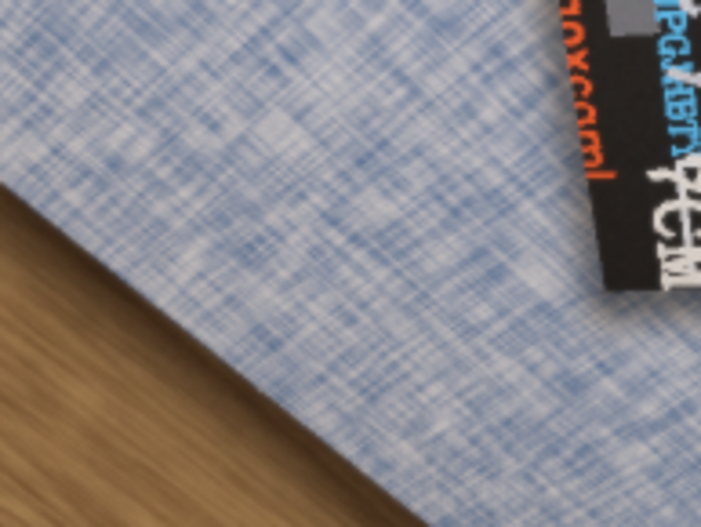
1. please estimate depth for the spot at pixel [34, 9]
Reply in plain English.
I'd say 327 mm.
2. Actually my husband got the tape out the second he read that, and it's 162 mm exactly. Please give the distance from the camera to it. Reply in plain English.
162 mm from the camera.
